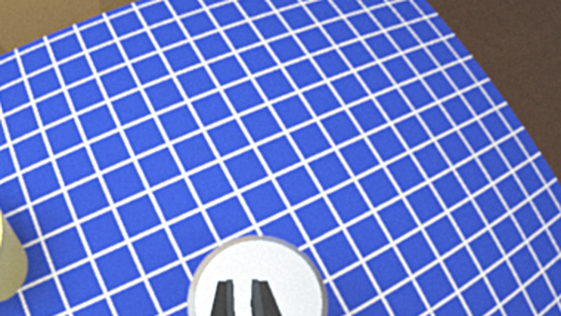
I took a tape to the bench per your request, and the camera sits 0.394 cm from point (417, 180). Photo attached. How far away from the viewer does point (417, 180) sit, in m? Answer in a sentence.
It looks closer to 0.394 meters, so I'd double-check that 0.394 cm.
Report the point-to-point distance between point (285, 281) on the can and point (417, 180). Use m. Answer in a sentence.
It's about 0.214 meters.
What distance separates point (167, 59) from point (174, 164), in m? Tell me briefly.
Close to 0.103 meters.
